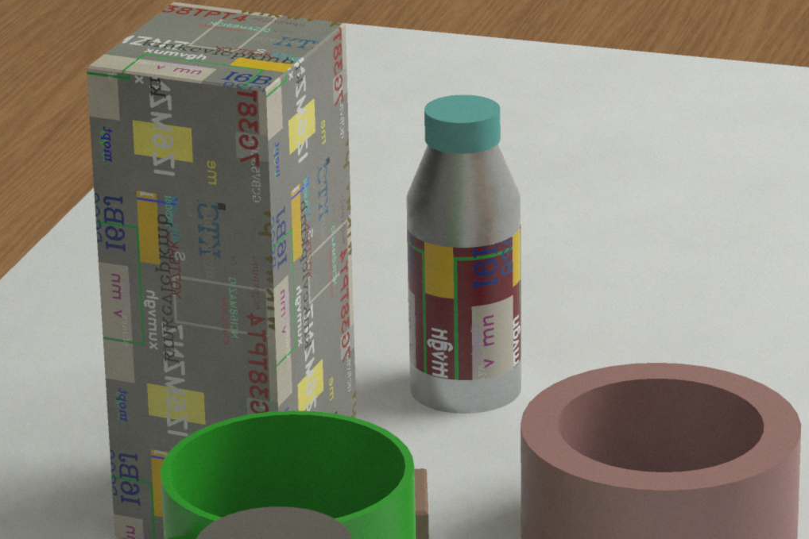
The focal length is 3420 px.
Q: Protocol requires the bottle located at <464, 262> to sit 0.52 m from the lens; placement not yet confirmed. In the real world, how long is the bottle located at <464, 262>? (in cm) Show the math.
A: Depth ≈ 136.7 cm
Endpoints: (461, 94), (466, 413)
Size in the image = sqrt((466 - 461)^2 + (413 - 94)^2) = 319 px
Real size = depth * size in the image / focal length = 136.7 * 319 / 3420 = 12.8 cm
